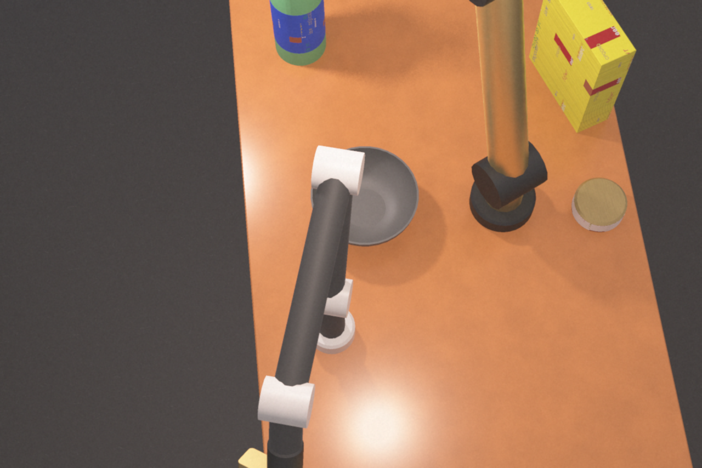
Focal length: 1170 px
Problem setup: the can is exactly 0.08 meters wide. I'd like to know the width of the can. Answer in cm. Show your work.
Real span ≈ 8.0 cm (your figure)
Answer: 8.0 cm
